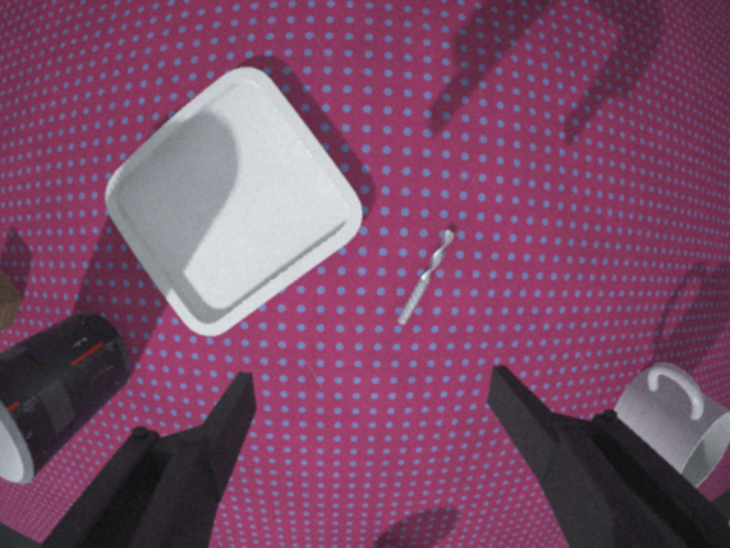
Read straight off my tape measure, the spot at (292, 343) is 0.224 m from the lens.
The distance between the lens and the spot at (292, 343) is 0.224 m.
